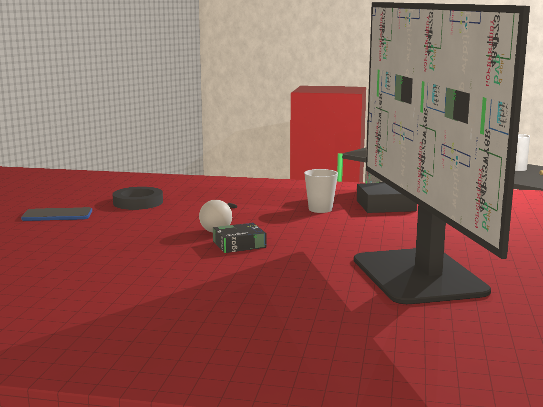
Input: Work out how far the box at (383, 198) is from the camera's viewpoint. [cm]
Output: 161.1 centimetres
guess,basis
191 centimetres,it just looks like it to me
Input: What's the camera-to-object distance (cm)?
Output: 161.1 centimetres
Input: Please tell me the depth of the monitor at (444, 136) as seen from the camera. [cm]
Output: 111.5 centimetres
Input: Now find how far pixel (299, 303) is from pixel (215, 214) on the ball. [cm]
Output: 36.5 centimetres
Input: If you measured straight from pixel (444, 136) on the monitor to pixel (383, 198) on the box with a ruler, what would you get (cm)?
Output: 50.5 centimetres
